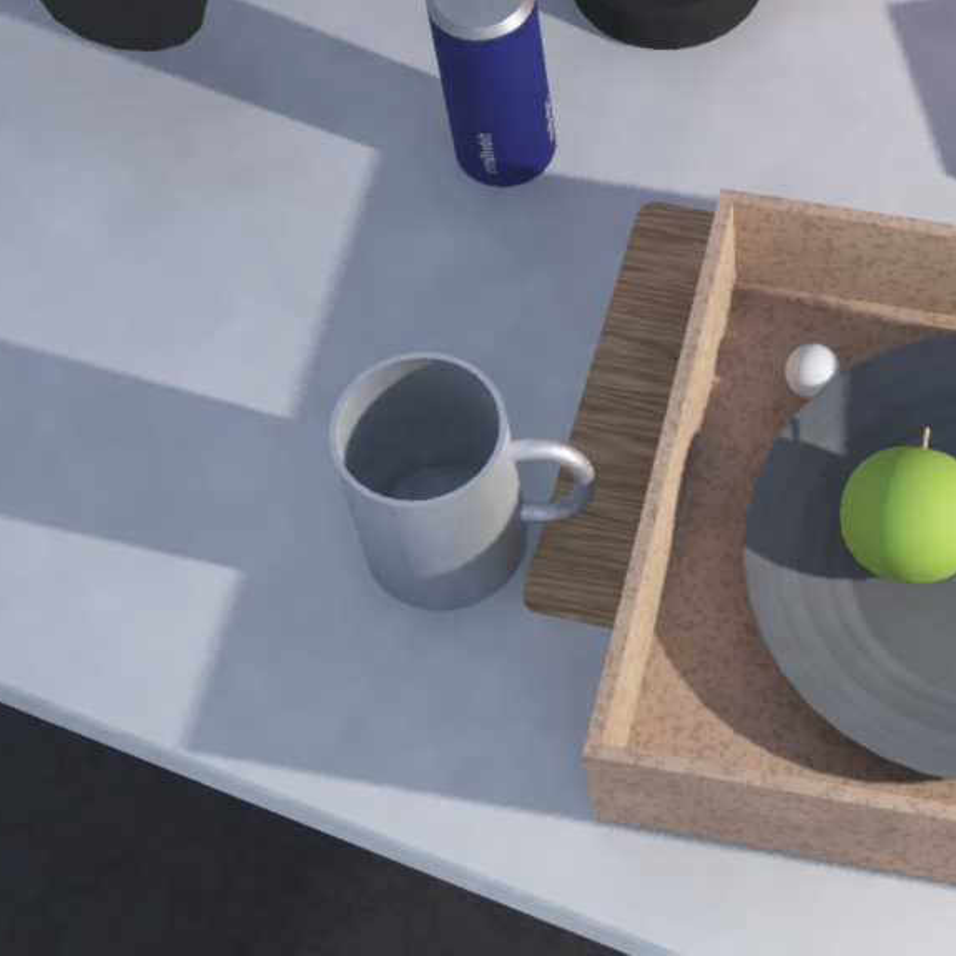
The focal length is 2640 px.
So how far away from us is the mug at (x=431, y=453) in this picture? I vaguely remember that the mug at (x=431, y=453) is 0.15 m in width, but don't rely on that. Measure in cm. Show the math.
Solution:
Actual size ≈ 12.1 cm
Endpoints: (347, 386), (521, 560)
Size in the image = √((521 − 347)² + (560 − 386)²) = 246 px
Distance = focal length × actual size / size in the image = 2640 × 12.1 / 246 = 129.9 cm
